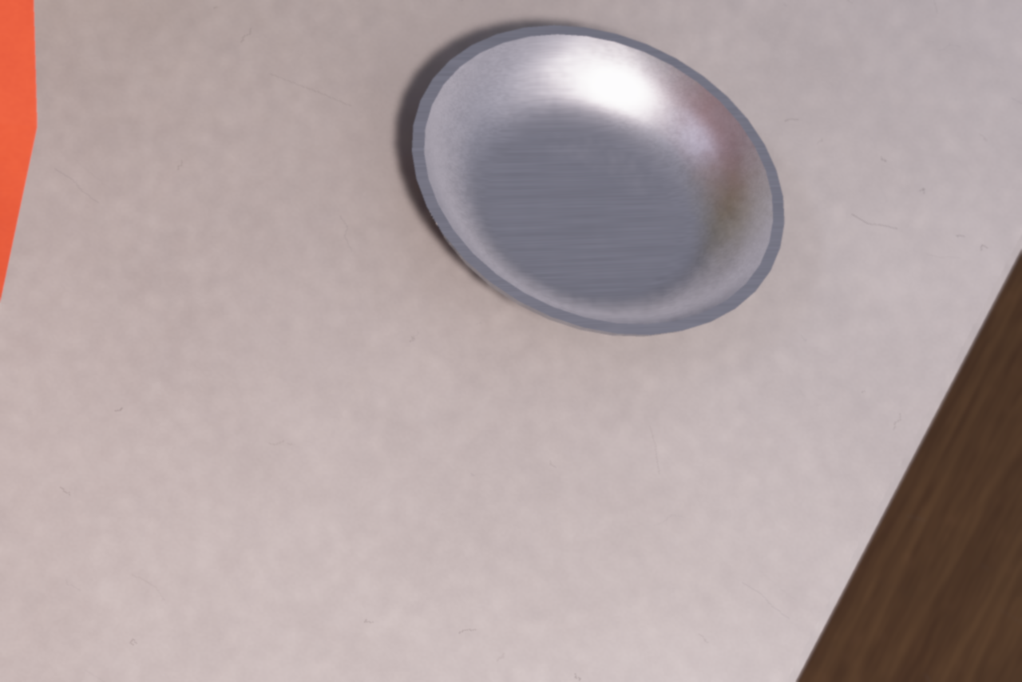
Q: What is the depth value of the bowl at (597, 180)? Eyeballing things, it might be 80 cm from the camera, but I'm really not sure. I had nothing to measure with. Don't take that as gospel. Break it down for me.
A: Physical size ≈ 9.4 cm
Opposite edges: (424, 94), (770, 268)
Apparent size = sqrt((770 - 424)^2 + (268 - 94)^2) = 387 px
Focal length ≈ 2740 px
Depth = focal length * physical size / apparent size = 2740 * 9.4 / 387 = 66.6 cm
